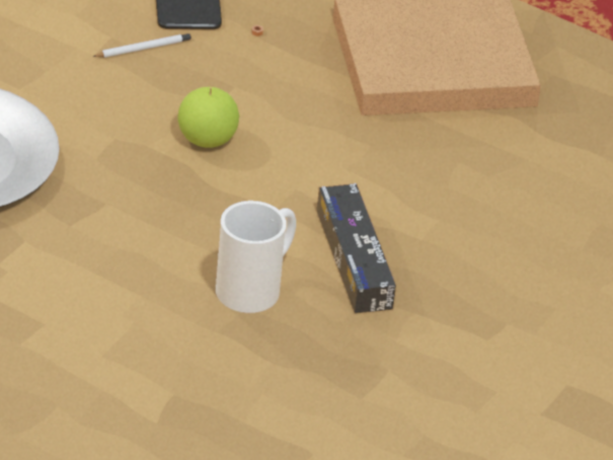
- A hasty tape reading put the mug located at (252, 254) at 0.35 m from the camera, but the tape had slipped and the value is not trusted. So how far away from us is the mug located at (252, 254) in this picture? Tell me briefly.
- The camera sees the mug located at (252, 254) at a depth of 3.98 m.
